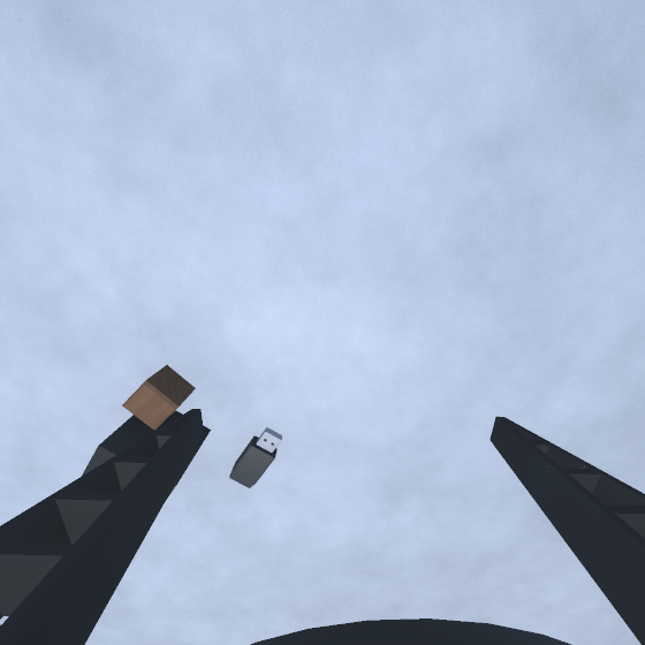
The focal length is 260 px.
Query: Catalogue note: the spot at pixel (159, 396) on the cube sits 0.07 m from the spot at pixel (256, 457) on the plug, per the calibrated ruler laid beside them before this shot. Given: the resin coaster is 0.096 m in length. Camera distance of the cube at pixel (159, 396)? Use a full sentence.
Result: In camera coordinates, the cube at pixel (159, 396) has a depth of 0.141 m.
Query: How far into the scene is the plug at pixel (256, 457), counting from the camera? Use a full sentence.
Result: The range from the camera to the plug at pixel (256, 457) is 0.167 m.
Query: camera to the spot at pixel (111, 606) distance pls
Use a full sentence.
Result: The spot at pixel (111, 606) is at a depth of 0.222 m.
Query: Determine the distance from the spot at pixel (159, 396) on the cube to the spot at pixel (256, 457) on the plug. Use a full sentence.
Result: Between the spot at pixel (159, 396) on the cube and the spot at pixel (256, 457) on the plug, the distance is 0.07 m.
